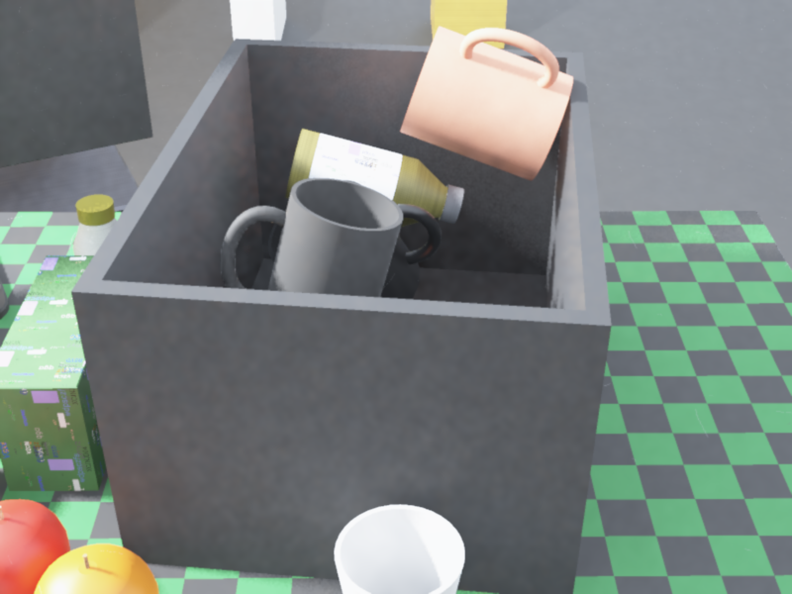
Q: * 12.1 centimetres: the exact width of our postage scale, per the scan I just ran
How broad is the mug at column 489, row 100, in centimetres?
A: 11.1
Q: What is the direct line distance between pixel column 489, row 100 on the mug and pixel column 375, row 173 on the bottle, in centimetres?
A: 10.7
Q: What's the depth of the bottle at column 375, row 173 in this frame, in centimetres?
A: 84.2
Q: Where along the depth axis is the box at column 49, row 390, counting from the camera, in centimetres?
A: 72.3
